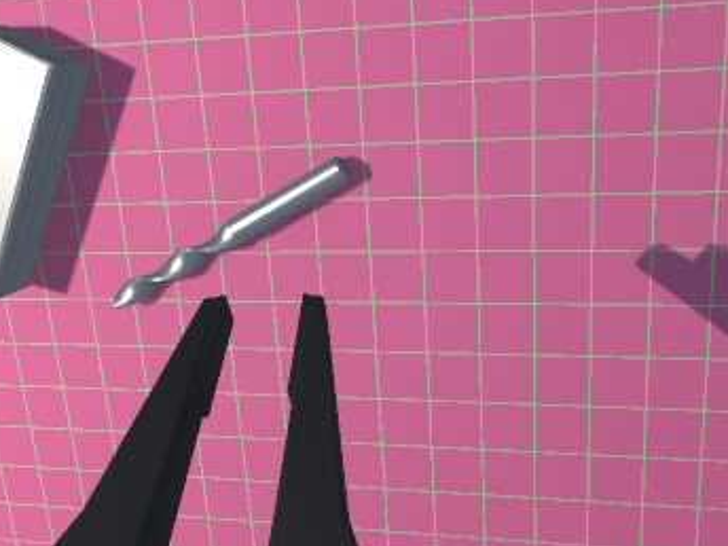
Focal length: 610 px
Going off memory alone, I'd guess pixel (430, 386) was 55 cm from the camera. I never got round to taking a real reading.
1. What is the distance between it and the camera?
~26.6 cm
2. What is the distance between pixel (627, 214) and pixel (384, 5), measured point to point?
~12.3 cm
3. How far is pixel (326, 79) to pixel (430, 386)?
~13.6 cm
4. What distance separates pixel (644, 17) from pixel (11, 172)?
~25.2 cm
